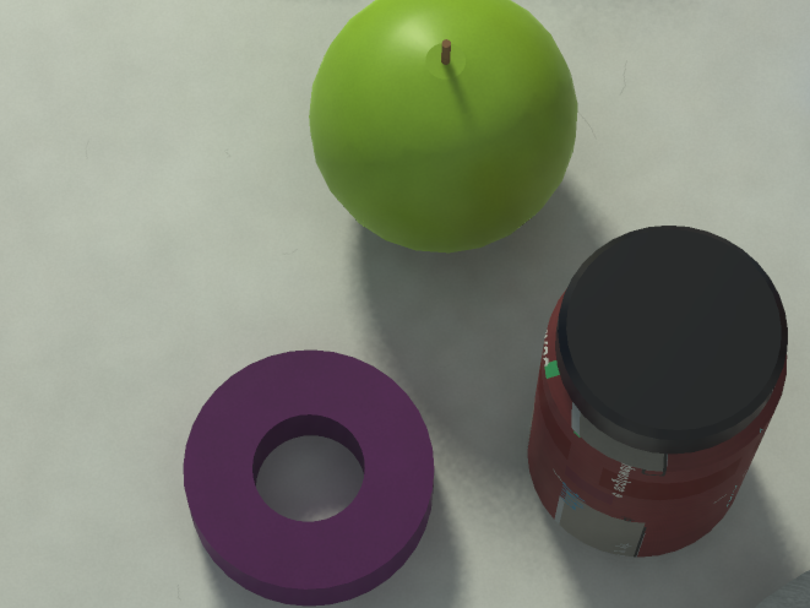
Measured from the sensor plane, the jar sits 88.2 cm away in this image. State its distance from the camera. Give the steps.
Distance = 88.2 cm (given)
Answer: 88.2 cm
